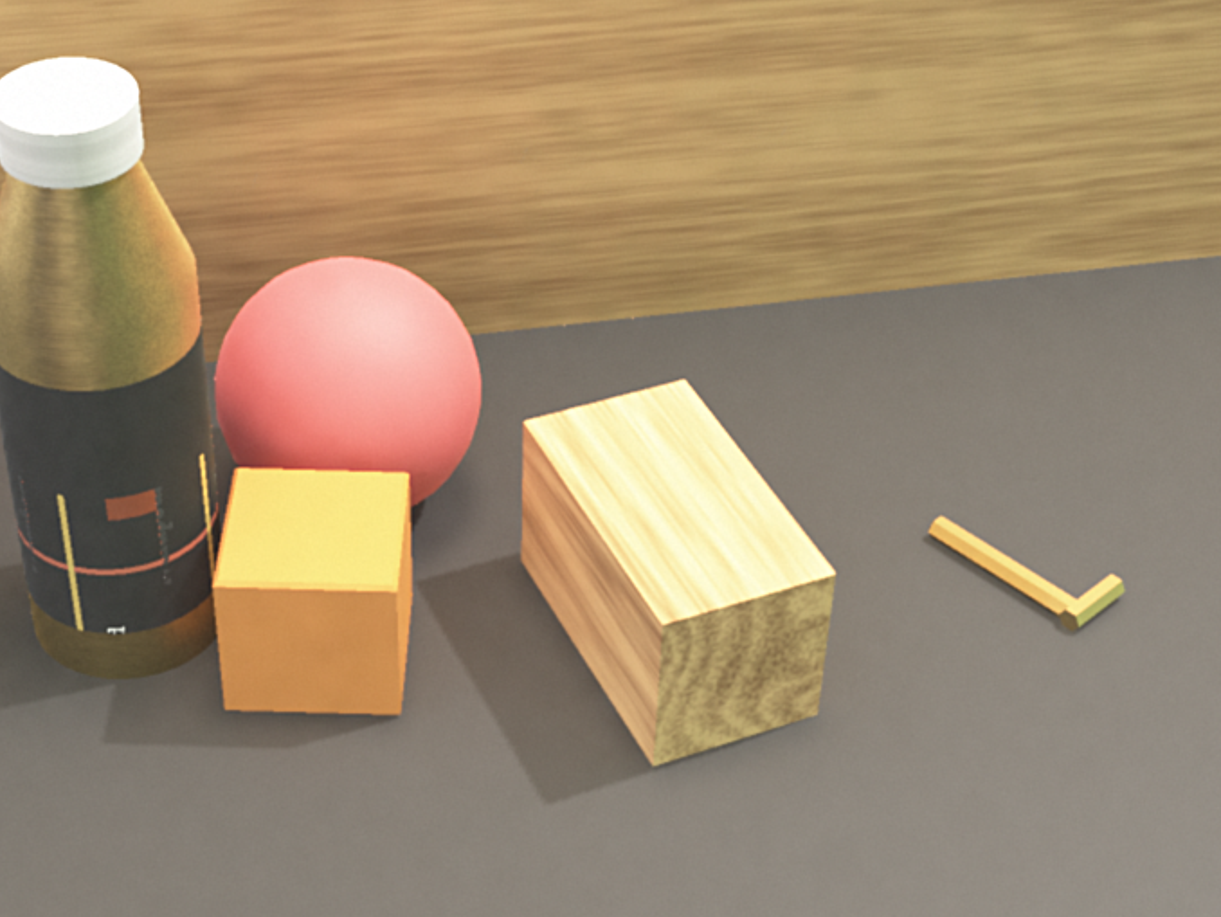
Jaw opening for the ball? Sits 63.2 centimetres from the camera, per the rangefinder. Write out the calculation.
Depth ~ 63.2 cm, as given
Edges: (223, 345), (480, 402)
Apparent size = sqrt((480 - 223)**2 + (402 - 345)**2) = 263 px
Focal length ~ 2400 px
True size = depth * apparent size / focal length = 63.2 * 263 / 2400 = 6.9 cm
